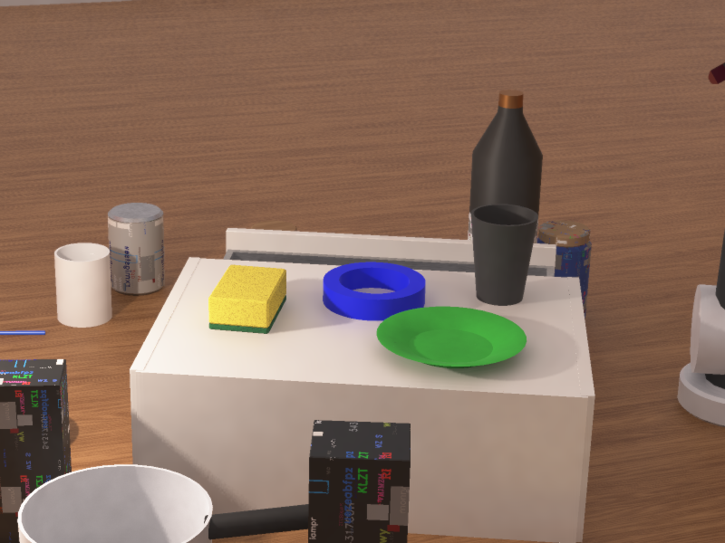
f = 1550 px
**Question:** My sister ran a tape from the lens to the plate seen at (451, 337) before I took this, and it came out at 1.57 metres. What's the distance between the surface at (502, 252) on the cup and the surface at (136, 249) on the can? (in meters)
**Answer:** 0.61 metres.

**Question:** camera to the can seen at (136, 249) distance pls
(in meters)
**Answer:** 2.05 metres.

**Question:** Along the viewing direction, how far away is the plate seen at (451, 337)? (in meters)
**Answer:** 1.57 metres.

